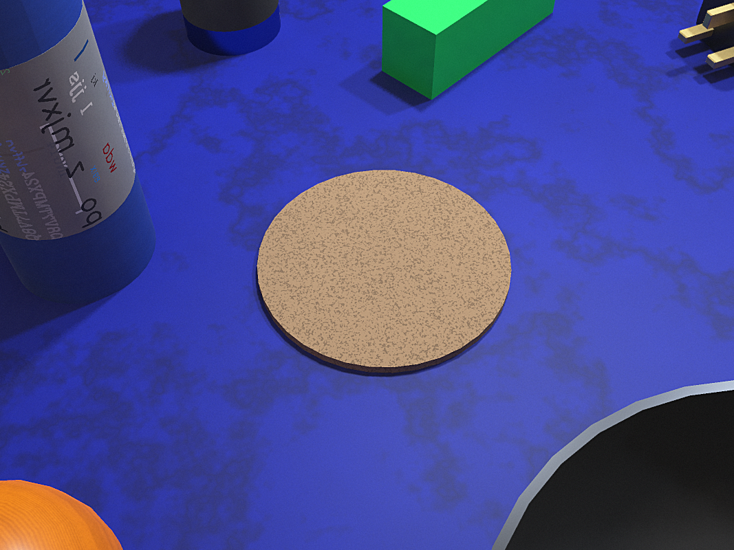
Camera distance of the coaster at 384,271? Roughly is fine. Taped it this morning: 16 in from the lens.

16 in

